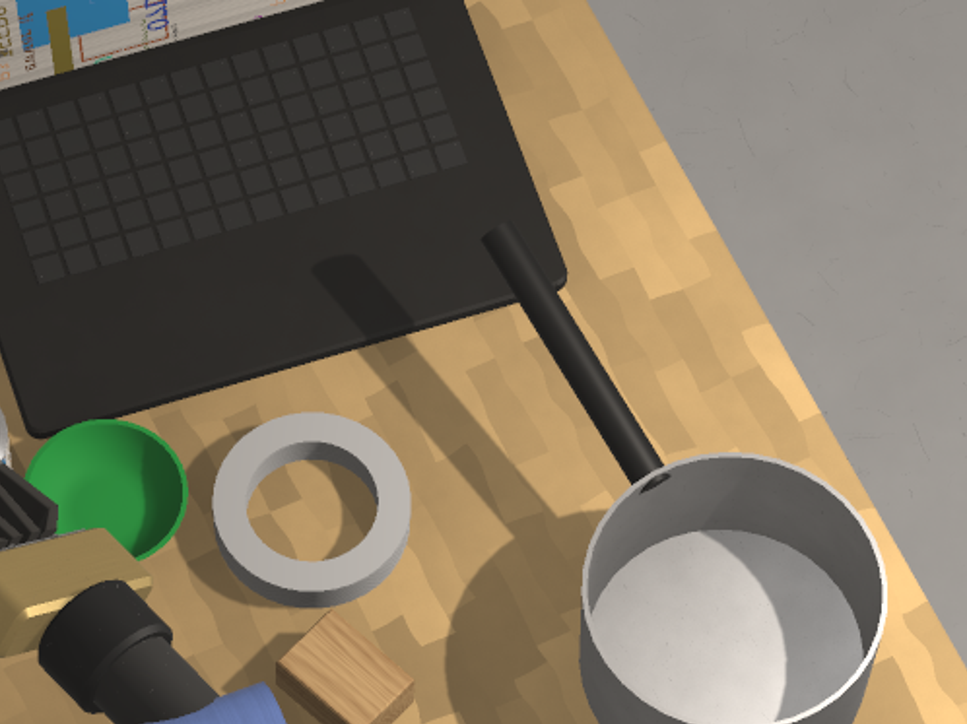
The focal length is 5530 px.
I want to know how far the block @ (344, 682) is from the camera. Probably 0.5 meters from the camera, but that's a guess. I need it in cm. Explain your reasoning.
Actual size: about 7.0 cm
Edge pixels: (298, 641), (391, 722)
Size in the image = sqrt((391 - 298)^2 + (722 - 641)^2) = 123 px
Depth = focal length * actual size / size in the image = 5530 * 7.0 / 123 = 314.7 cm
